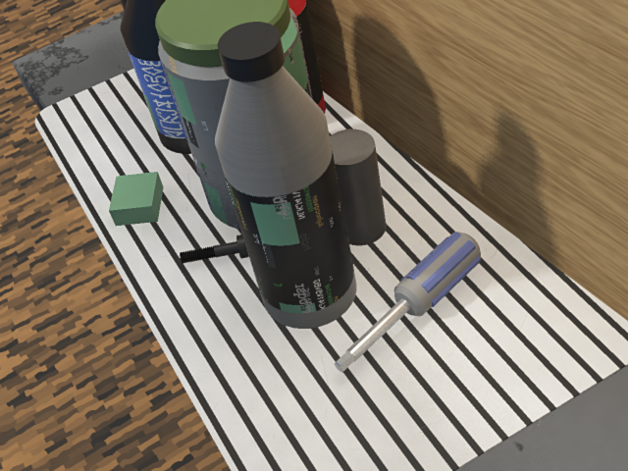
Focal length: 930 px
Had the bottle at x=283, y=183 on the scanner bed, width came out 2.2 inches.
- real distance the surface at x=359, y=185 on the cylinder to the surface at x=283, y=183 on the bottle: 3.8 inches
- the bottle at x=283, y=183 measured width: 2.2 inches
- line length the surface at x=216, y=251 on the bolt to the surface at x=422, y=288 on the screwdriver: 5.4 inches
